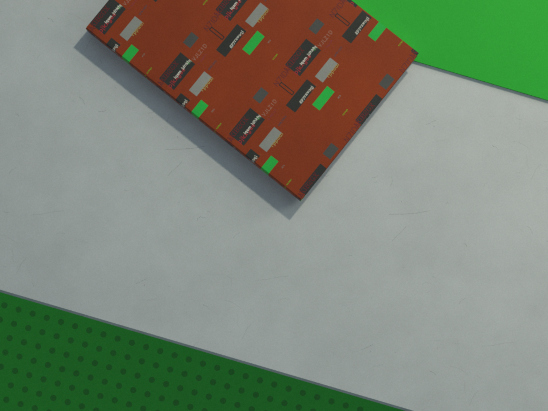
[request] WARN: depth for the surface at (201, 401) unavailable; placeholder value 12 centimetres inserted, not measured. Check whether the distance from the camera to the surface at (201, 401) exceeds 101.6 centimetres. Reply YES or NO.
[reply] YES.
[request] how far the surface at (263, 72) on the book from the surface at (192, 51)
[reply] 5.8 centimetres.
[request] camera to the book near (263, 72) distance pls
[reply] 92.7 centimetres.
